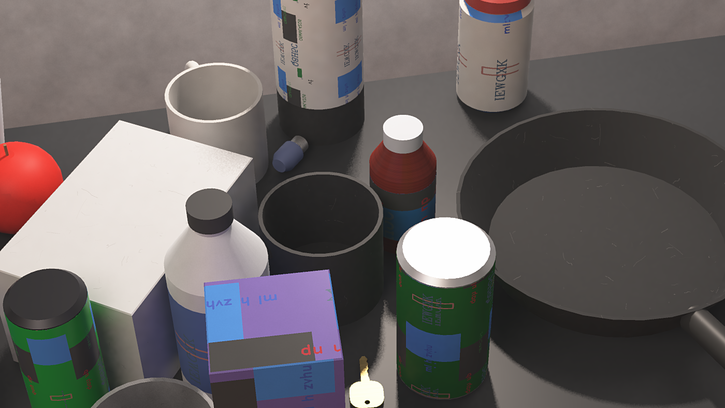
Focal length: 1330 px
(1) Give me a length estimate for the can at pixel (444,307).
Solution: Roughly 13.2 centimetres.
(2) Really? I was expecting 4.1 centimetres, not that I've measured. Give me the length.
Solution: Roughly 13.2 centimetres.
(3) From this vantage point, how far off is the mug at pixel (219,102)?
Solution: Roughly 113.6 centimetres.
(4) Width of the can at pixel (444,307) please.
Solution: Roughly 6.4 centimetres.
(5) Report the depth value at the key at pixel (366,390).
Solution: Roughly 94.6 centimetres.
